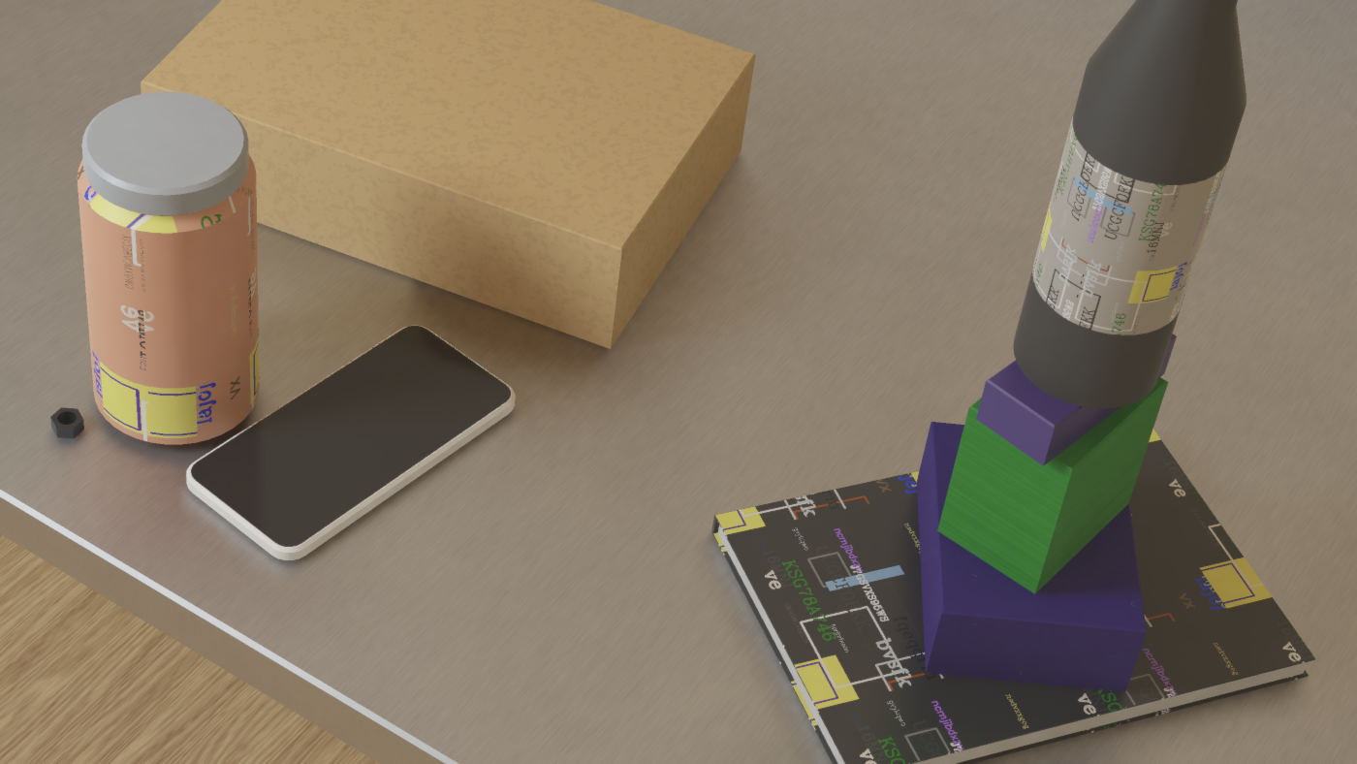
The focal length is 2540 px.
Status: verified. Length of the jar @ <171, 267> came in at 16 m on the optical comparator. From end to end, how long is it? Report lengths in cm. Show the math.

16 m can't be right, so I'll go by the picture.
Depth ≈ 111.3 cm
Edge pixels: (165, 92), (171, 443)
Apparent size = √((171 − 165)² + (443 − 92)²) = 351 px
Real size = depth × apparent size / focal length = 111.3 × 351 / 2540 = 15.4 cm
